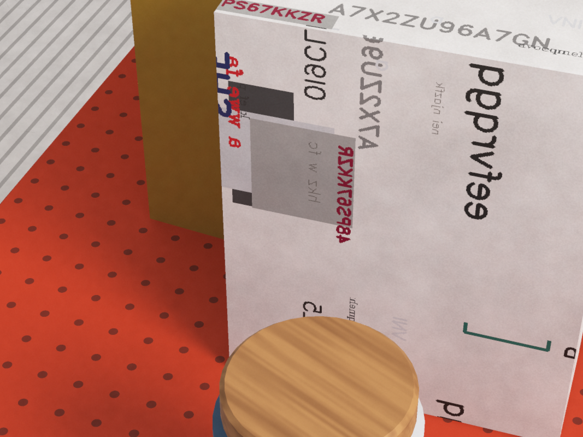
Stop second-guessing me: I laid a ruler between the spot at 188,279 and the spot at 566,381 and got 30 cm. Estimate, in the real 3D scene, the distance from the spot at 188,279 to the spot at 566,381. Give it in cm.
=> The answer is 30 cm.
